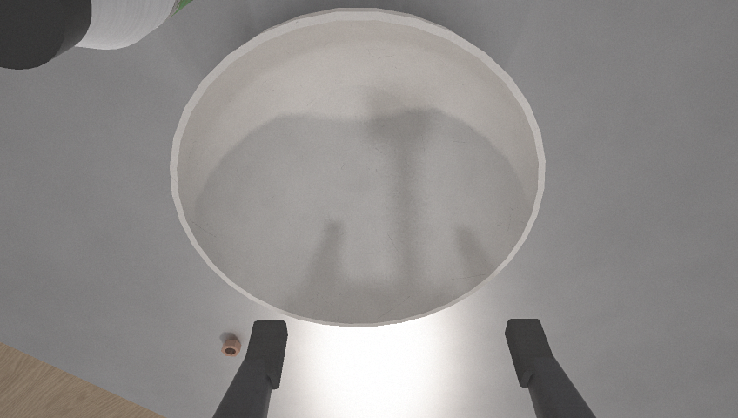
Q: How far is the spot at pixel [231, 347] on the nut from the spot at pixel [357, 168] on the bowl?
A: I'd say 191 mm.
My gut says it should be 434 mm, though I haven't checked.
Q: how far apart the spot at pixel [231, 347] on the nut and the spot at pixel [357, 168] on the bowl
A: Just about 191 mm.
